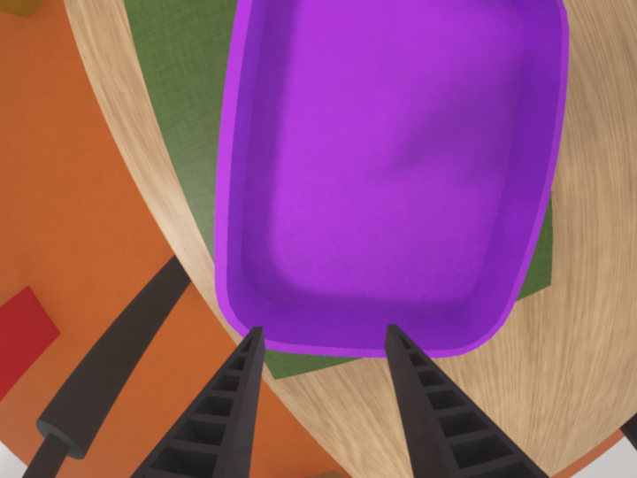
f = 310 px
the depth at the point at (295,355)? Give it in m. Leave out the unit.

0.229

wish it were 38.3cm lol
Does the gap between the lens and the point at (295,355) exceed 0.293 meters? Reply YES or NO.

NO.

